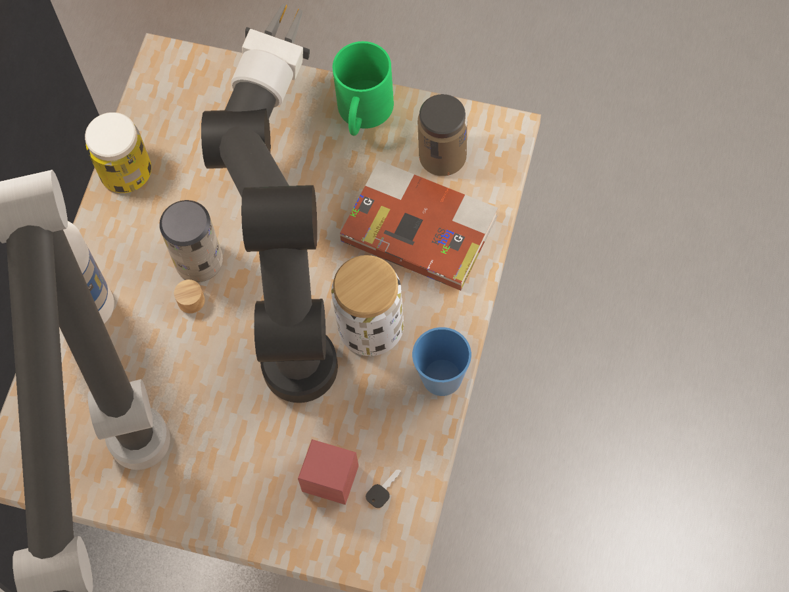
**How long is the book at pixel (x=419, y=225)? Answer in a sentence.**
The overall length of the book at pixel (x=419, y=225) works out to 0.6 feet.

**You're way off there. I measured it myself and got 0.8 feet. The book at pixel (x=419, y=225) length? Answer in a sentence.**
The longest visible dimension of the book at pixel (x=419, y=225) is 0.8 feet.

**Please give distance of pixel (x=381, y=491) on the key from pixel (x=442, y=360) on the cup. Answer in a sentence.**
The direct distance between pixel (x=381, y=491) on the key and pixel (x=442, y=360) on the cup works out to 0.9 feet.

